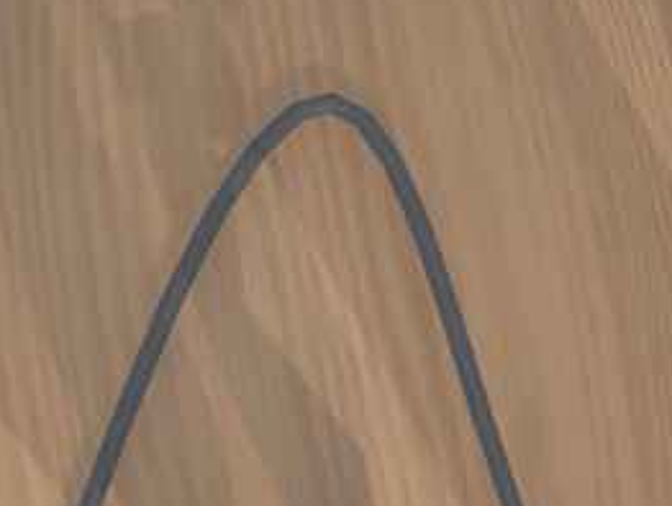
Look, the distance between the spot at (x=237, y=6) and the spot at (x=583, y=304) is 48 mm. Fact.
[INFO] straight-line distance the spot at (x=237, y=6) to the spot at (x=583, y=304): 48 mm
